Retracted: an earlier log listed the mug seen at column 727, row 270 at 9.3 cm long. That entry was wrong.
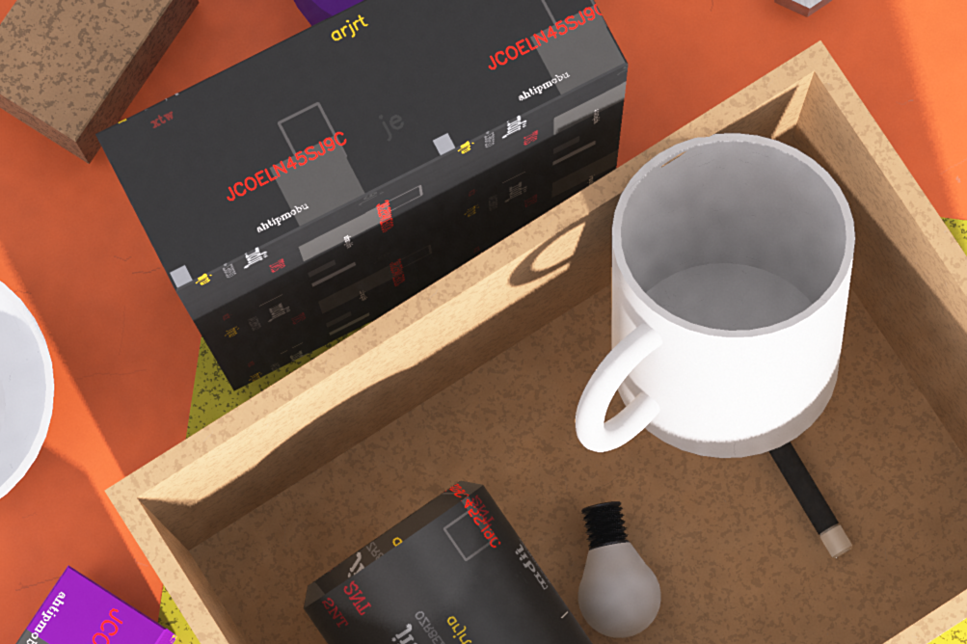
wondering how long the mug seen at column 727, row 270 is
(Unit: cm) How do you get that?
Distance ~ 112.8 cm
Edge pixels: (695, 453), (756, 136)
Span in pixels = sqrt((756 - 695)**2 + (453 - 136)**2) = 323 px
Focal length ~ 3130 px
Real span = distance * span in pixels / focal length = 112.8 * 323 / 3130 = 11.6 cm
